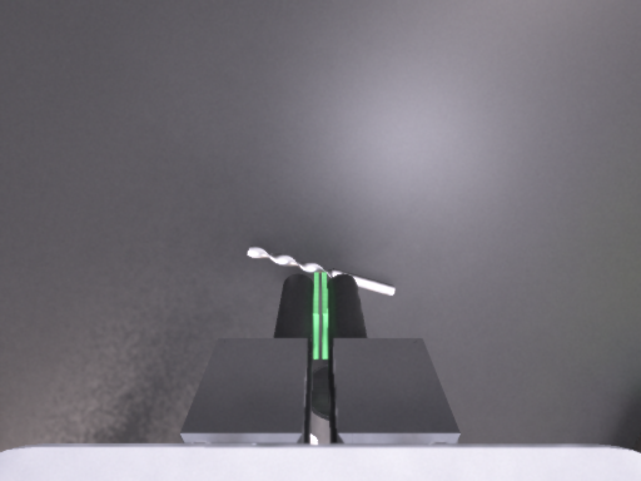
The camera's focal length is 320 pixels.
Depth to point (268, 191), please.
101 mm
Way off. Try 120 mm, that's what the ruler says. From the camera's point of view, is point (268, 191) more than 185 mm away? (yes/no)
no
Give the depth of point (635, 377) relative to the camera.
168 mm
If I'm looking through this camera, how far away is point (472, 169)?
119 mm
